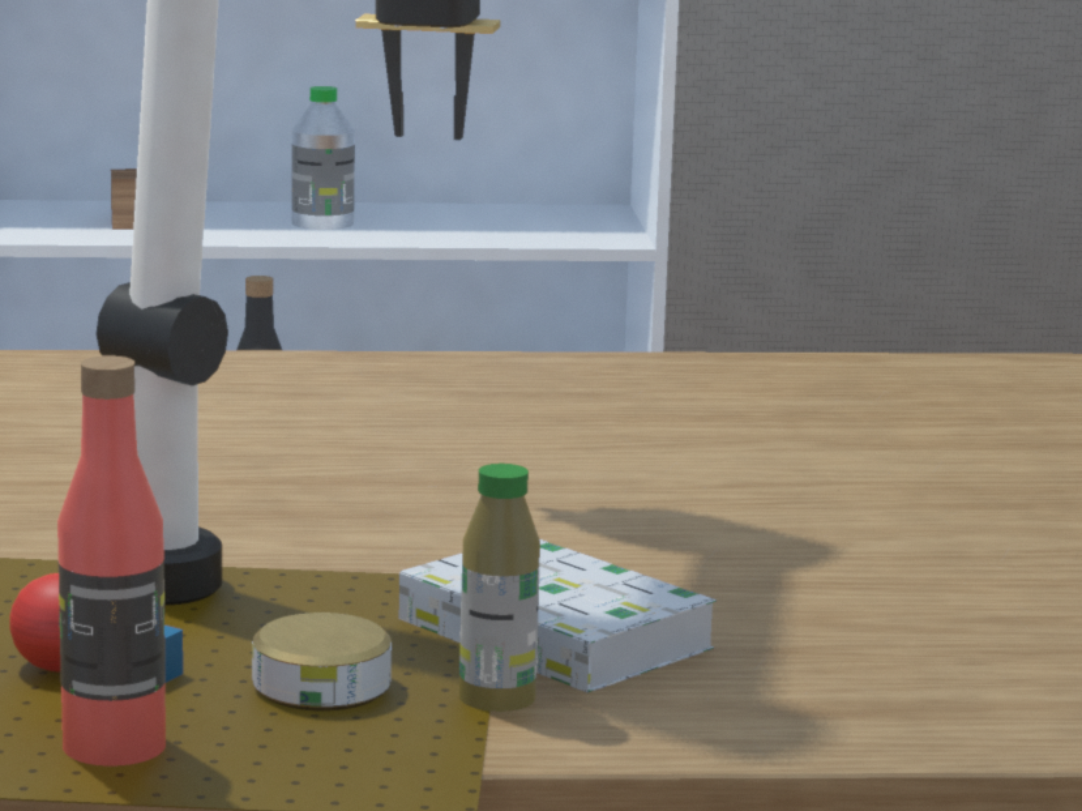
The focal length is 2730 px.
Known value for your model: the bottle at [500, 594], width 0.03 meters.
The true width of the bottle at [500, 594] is 0.03 meters.
